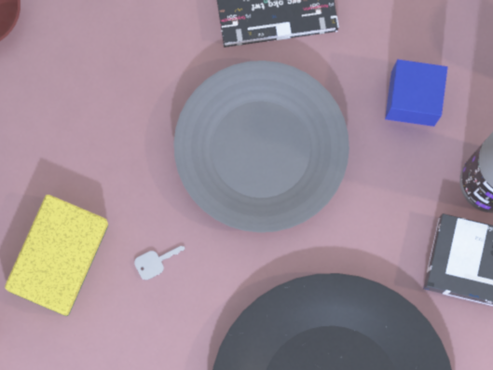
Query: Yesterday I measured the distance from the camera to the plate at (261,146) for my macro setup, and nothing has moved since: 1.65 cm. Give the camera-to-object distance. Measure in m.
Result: 1.65 cm can't be right. It looks like about 1.65 metres.
